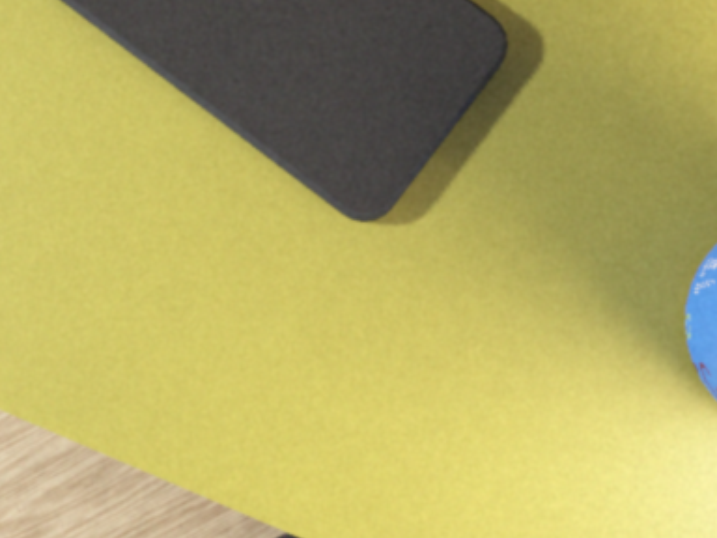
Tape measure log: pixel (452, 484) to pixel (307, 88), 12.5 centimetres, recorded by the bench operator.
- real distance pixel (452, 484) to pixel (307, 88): 12.5 centimetres
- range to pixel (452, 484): 48.6 centimetres
